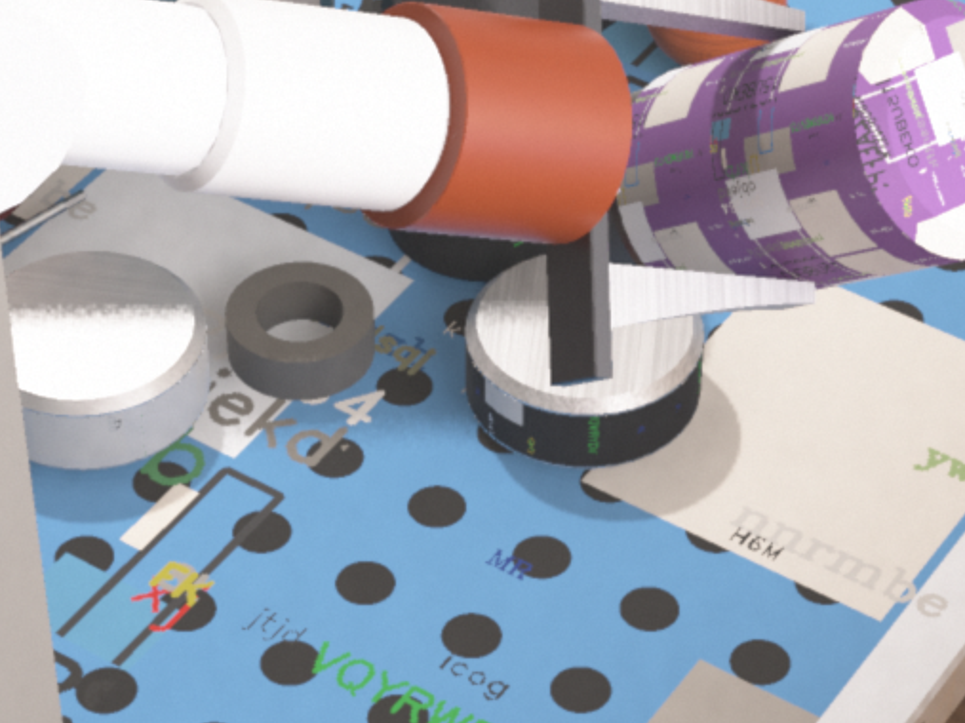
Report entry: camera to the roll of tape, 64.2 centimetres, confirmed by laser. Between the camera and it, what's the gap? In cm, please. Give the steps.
Depth = 64.2 cm (from the question)
There's nothing to calculate: the depth is 64.2 cm.
